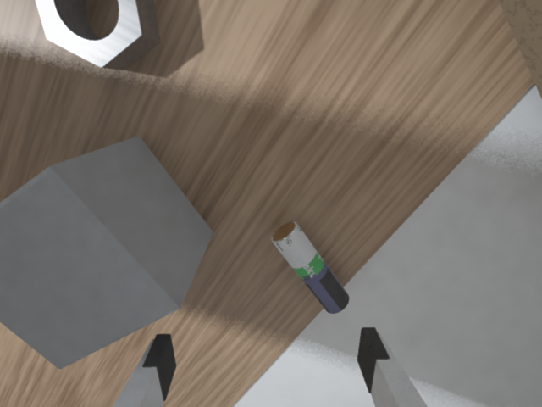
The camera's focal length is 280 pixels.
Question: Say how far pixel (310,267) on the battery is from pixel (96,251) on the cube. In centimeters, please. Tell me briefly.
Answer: Roughly 8.6 cm.

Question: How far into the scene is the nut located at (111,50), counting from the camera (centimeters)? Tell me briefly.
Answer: I'd say 9.5 cm.

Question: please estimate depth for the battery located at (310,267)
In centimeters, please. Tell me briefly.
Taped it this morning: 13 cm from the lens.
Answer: 13 cm from the camera.

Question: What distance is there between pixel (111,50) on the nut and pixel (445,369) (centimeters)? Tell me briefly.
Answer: 23.9 cm

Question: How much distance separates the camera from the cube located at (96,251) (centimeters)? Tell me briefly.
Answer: It's 8.1 cm away.

